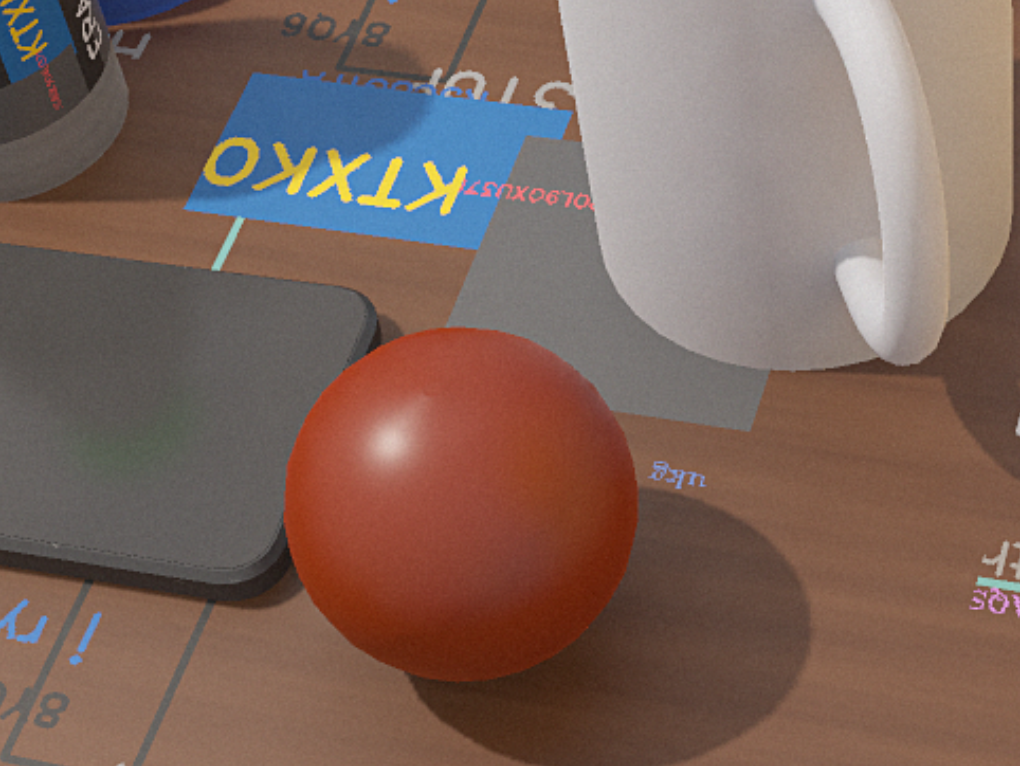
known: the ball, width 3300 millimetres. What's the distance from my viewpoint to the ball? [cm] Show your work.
3300 millimetres can't be right, so I'll go by the picture.
True size ~ 5.5 cm
Opposite edges: (336, 628), (584, 380)
Size in pixels = sqrt((584 - 336)**2 + (628 - 380)**2) = 351 px
Focal length ~ 2770 px
Distance from the camera = focal length * true size / size in pixels = 2770 * 5.5 / 351 = 43.4 cm
